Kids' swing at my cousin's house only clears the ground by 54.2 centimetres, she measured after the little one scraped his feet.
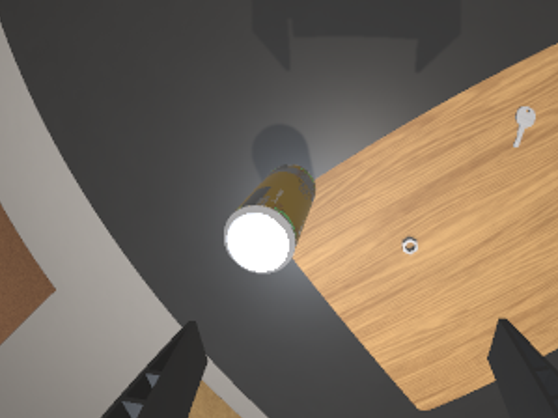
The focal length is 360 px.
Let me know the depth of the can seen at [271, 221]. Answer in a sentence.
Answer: The distance between the lens and the can seen at [271, 221] is 24.3 centimetres.
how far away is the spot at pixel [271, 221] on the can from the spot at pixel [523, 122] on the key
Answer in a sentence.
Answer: Measured point to point, the spot at pixel [523, 122] on the key and the spot at pixel [271, 221] on the can are 26.8 centimetres apart.
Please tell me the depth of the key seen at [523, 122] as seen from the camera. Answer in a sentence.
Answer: Relative to the camera, the key seen at [523, 122] sits at a depth of 29.3 centimetres.
